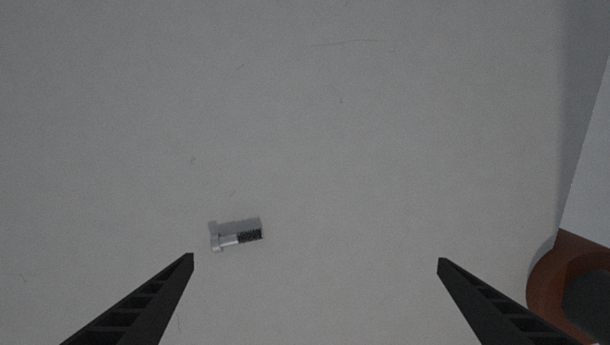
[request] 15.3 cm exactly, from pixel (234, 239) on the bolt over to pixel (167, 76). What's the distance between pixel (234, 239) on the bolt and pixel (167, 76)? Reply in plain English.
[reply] 15.3 cm
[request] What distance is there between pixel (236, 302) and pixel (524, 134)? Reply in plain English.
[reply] I get 31.4 cm.
